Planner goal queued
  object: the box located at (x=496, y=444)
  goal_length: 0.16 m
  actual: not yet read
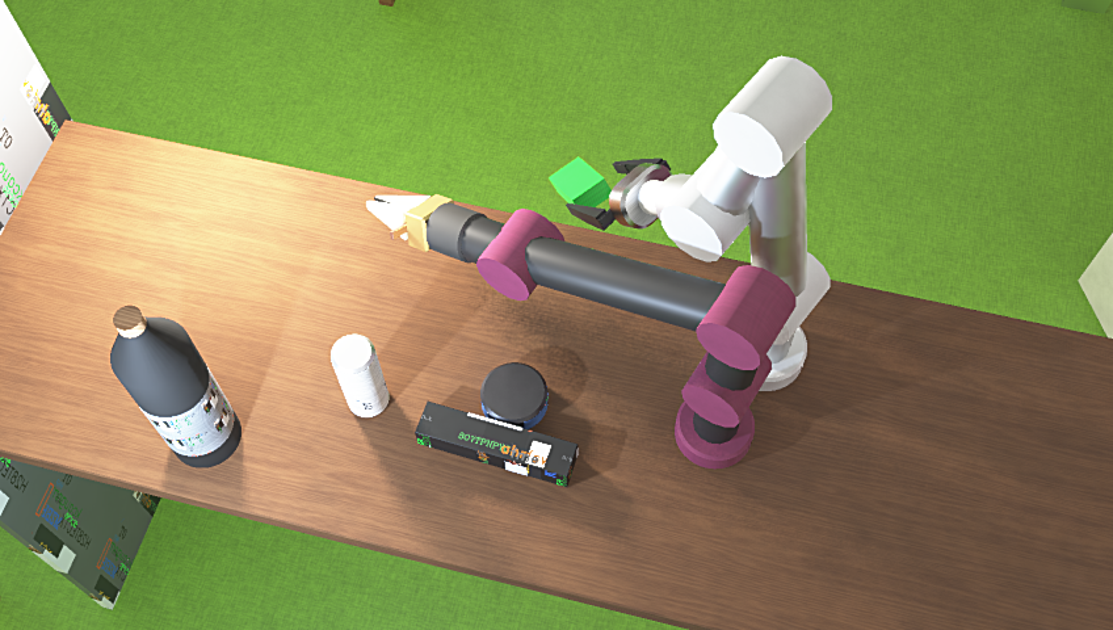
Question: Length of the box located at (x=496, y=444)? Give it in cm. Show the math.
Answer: Distance from the camera: about 147.2 cm
Edges: (419, 421), (573, 465)
Apparent size = sqrt((573 - 419)^2 + (465 - 421)^2) = 160 px
Focal length: about 1200 px
Physical size = distance from the camera * apparent size / focal length = 147.2 * 160 / 1200 = 19.6 cm
